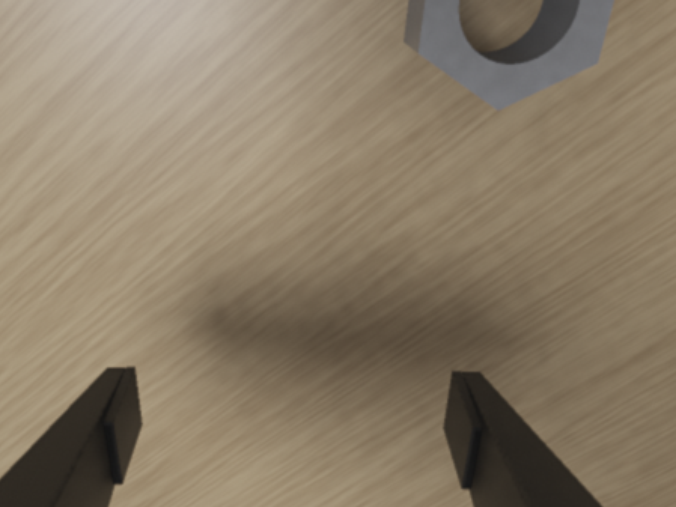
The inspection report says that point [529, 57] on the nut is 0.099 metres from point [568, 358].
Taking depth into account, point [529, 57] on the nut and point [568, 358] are 0.099 metres apart.
